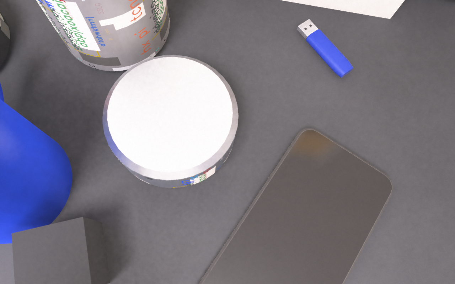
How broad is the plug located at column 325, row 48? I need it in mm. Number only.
14
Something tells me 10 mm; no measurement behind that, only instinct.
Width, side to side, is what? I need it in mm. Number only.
14
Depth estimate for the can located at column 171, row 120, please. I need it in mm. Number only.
217
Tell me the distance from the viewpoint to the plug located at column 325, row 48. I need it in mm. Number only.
271
